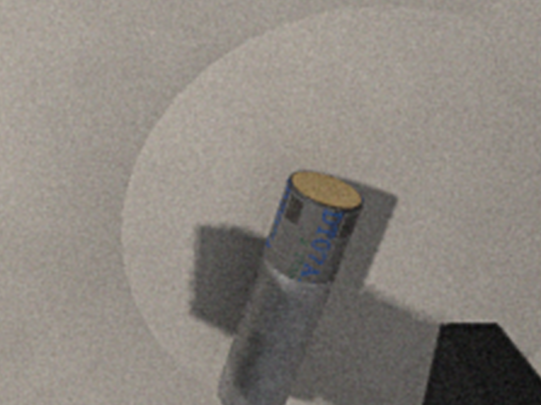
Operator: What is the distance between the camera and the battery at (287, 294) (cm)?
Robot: 17.5
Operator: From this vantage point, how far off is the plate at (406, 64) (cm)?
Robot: 17
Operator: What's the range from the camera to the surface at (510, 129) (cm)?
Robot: 18.1
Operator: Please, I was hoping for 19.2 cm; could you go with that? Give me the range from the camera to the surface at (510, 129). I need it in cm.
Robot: 18.1
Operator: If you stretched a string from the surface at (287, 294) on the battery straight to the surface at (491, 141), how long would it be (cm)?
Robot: 6.1
